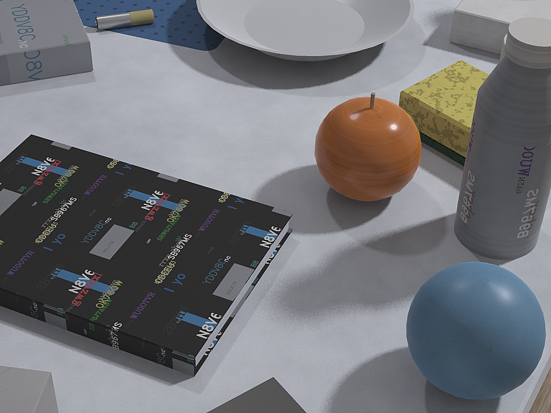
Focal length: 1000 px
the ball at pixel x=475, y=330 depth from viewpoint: 18 in
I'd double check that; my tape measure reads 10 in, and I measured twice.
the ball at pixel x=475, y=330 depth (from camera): 10 in
